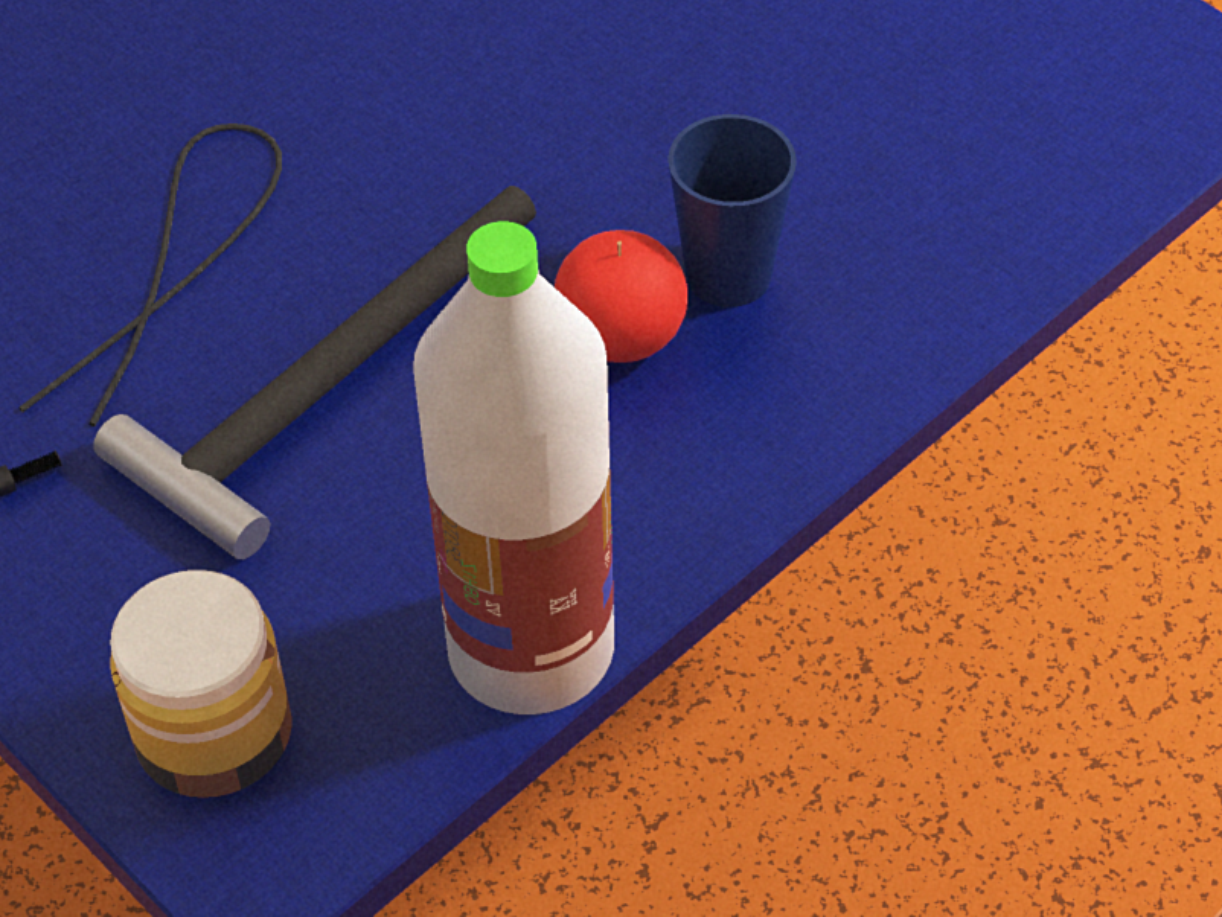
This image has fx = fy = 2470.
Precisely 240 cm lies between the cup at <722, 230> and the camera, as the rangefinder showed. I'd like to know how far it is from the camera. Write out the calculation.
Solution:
Depth = 240.0 cm (from the question)
No estimate is needed, so the answer is 240.0 cm.
